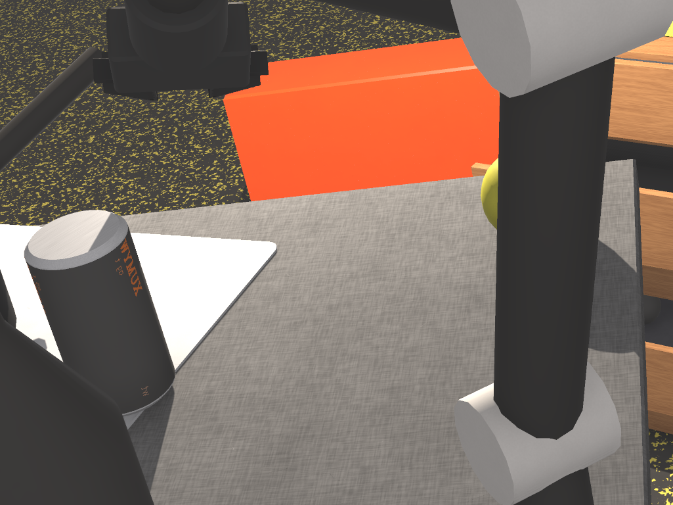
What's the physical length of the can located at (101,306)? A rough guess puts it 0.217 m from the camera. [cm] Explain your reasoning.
Depth ≈ 98.2 cm
Endpoints: (66, 215), (138, 411)
Size in the image = √((138 − 66)² + (411 − 215)²) = 209 px
Focal length ≈ 1540 px
True size = depth × size in the image / focal length = 98.2 × 209 / 1540 = 13.3 cm
